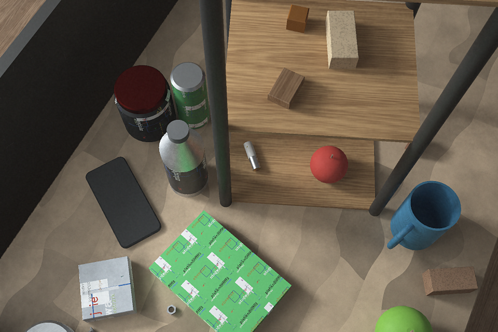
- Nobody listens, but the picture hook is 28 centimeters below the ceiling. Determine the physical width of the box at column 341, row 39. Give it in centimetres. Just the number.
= 3.7
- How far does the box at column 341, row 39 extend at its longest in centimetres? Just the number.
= 7.4
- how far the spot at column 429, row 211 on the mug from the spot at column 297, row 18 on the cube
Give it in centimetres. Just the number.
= 39.5
